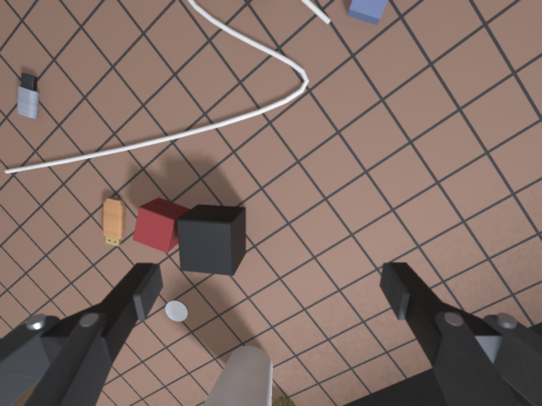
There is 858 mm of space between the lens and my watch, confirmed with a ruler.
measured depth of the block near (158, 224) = 247 mm.
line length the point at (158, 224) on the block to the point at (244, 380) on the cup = 157 mm.
